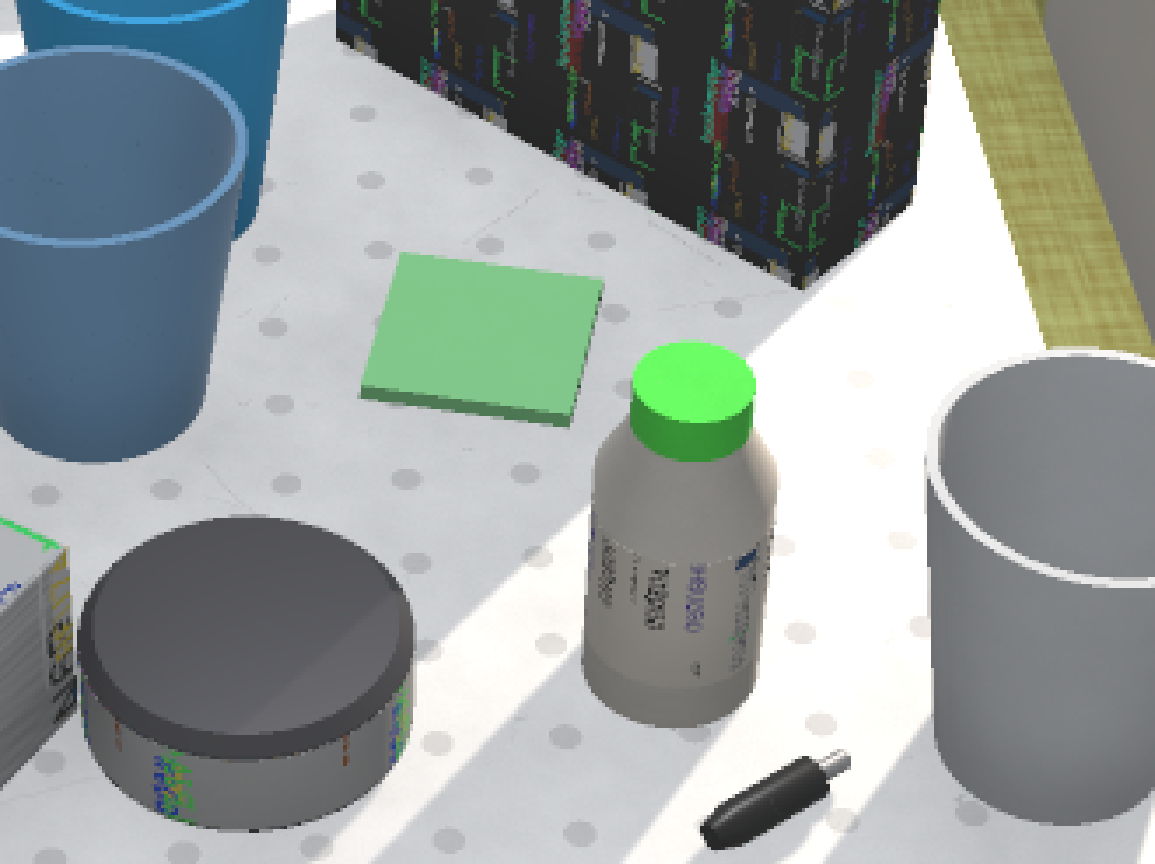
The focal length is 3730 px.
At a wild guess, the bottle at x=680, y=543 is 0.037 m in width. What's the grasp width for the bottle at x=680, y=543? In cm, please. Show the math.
Depth: about 92.3 cm
Opposite edges: (592, 527), (770, 543)
Apparent span = sqrt((770 - 592)^2 + (543 - 527)^2) = 179 px
Actual span = depth * apparent span / focal length = 92.3 * 179 / 3730 = 4.4 cm
